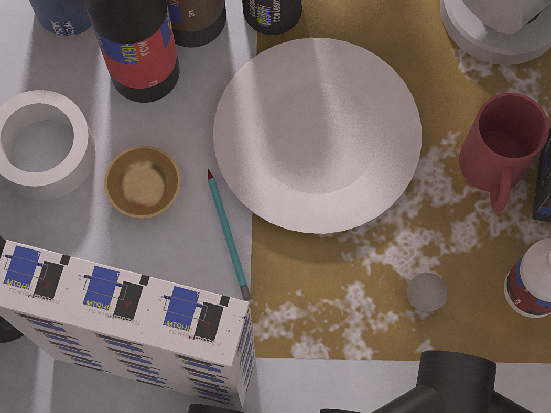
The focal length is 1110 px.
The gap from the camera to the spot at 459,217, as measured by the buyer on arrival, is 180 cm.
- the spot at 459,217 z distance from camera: 180 cm.
